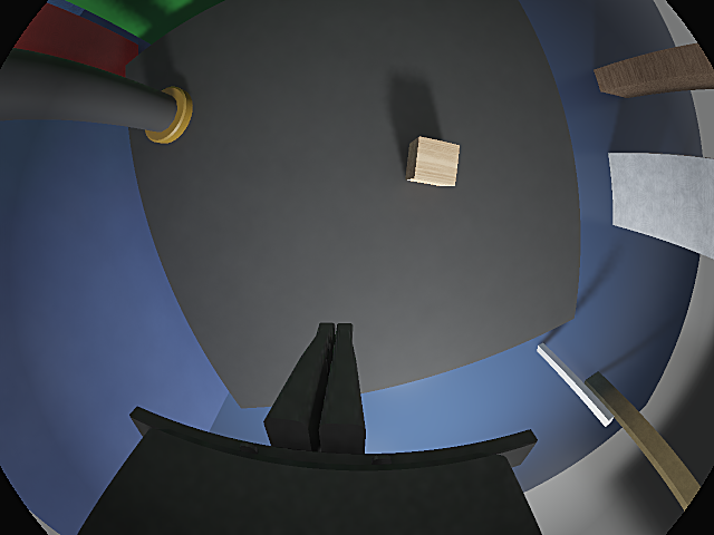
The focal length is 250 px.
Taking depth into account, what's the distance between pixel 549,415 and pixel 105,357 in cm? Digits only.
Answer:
259.2
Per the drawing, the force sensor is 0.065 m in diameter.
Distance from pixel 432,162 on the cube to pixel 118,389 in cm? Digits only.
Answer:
53.7
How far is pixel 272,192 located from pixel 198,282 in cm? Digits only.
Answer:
19.1
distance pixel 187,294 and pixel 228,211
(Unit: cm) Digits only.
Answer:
16.4
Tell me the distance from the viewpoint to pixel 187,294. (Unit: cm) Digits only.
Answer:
35.6
